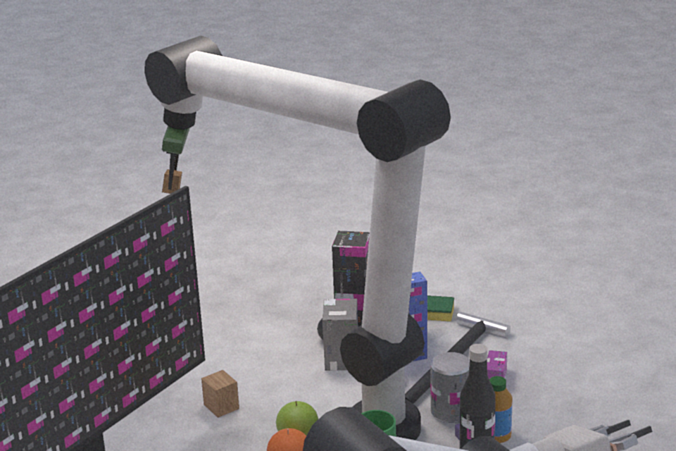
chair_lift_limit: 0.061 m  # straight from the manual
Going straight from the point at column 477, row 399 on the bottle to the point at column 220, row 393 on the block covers 0.5 m.
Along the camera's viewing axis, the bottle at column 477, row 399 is 2.15 m out.
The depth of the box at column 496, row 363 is 2.44 m.
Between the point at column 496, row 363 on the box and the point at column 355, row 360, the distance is 0.35 m.
